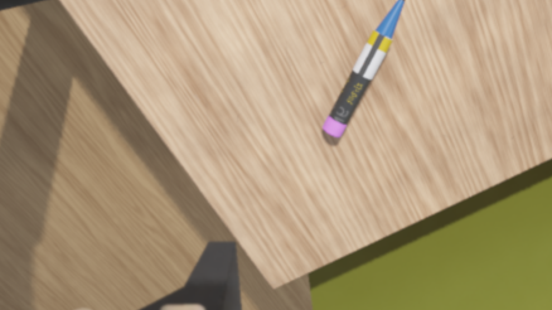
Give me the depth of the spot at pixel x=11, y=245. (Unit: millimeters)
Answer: 1231 millimetres
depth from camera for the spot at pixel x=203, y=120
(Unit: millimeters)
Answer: 376 millimetres
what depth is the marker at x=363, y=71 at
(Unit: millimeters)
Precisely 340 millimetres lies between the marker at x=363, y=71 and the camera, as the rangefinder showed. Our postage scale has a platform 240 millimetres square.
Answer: 340 millimetres
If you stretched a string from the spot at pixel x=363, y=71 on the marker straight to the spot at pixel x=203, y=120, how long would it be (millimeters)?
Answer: 133 millimetres
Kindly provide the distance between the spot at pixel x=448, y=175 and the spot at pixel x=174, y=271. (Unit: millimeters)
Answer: 1018 millimetres
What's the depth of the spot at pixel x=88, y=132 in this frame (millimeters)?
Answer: 1095 millimetres
